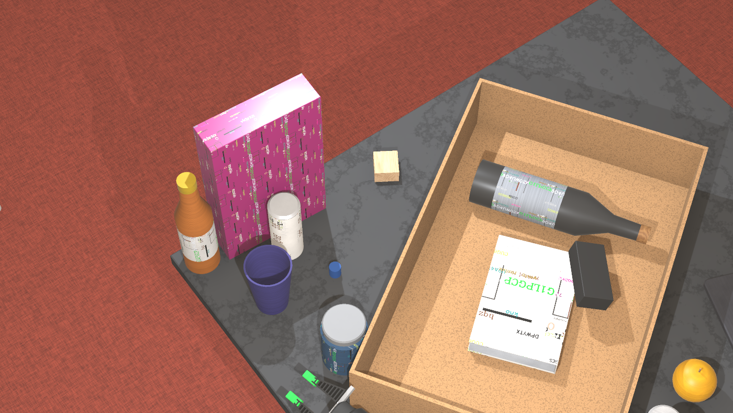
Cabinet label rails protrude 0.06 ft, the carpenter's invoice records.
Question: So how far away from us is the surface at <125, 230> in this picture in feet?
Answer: 10.6 ft.

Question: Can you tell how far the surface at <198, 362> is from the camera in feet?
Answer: 9.9 ft.

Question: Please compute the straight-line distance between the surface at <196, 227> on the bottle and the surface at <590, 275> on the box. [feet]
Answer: 2.1 ft.

